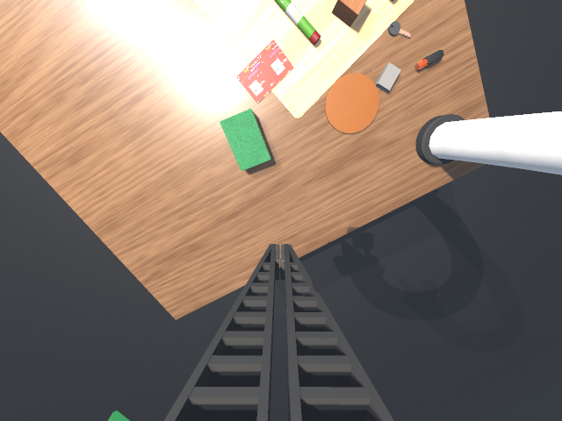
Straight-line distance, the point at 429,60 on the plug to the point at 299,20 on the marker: 227 mm.
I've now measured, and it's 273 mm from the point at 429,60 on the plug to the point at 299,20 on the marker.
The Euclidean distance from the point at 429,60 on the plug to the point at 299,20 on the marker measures 273 mm.
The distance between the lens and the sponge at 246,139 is 447 mm.
